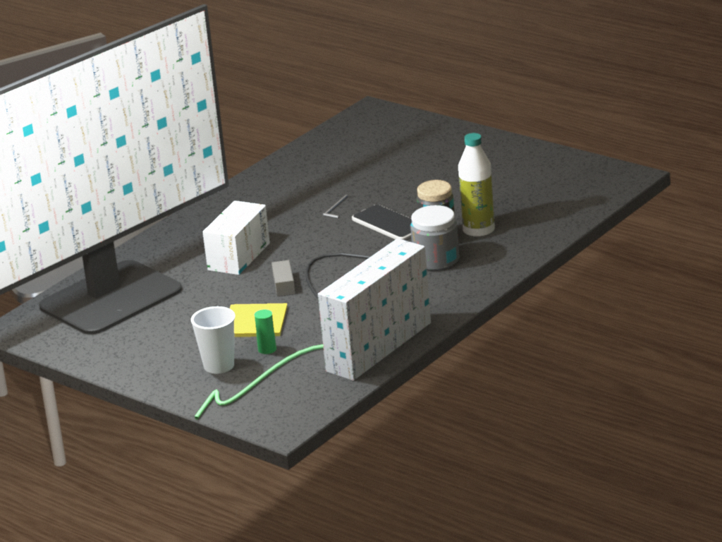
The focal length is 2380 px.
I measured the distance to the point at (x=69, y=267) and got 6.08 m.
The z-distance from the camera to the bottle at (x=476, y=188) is 4.85 m.
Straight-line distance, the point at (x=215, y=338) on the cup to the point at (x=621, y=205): 1 m.
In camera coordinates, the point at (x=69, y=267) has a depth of 6.08 m.
